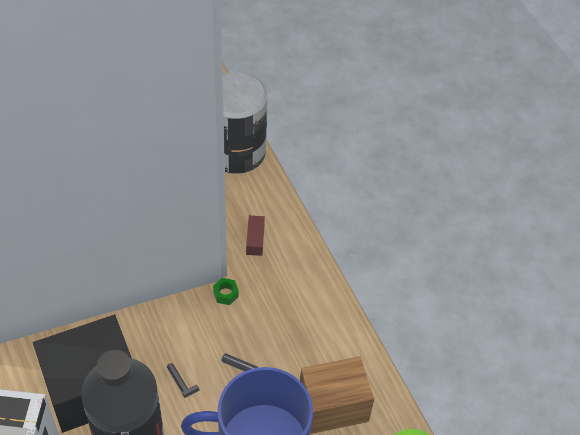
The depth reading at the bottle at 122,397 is 92 cm.
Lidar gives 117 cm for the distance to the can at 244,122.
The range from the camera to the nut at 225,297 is 113 cm.
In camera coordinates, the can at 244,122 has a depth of 117 cm.
